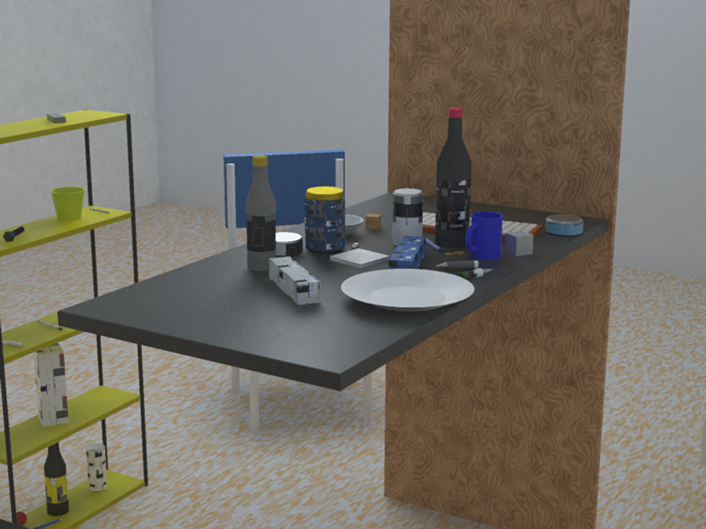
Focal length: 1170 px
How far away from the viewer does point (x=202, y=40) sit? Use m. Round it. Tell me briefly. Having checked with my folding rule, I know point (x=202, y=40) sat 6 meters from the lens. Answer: I'll go with the given 6 meters.
